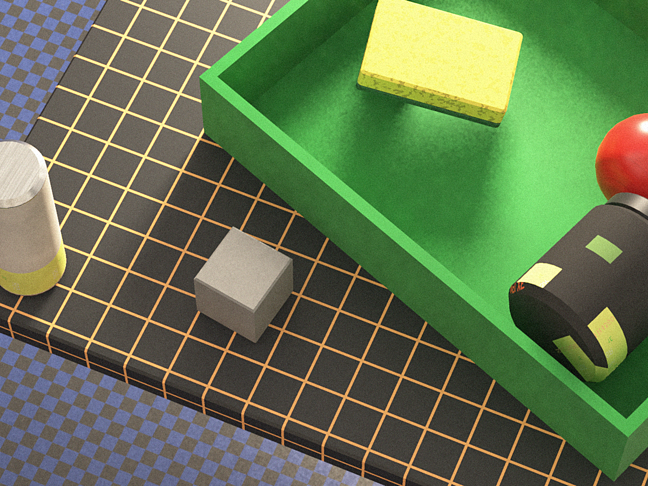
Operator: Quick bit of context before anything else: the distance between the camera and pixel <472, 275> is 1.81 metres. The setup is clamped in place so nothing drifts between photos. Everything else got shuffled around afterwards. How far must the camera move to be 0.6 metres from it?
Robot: 1.21 metres.
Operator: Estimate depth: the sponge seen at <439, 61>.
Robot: Approximately 1.83 metres.
